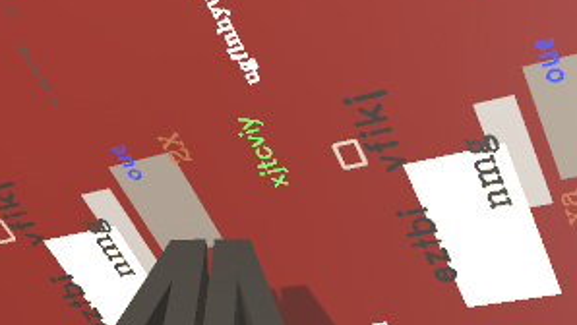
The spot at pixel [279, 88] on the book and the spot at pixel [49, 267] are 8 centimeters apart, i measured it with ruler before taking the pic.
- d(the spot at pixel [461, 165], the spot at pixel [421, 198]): 1 centimeter.
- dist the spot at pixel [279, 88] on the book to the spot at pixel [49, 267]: 8 centimeters.
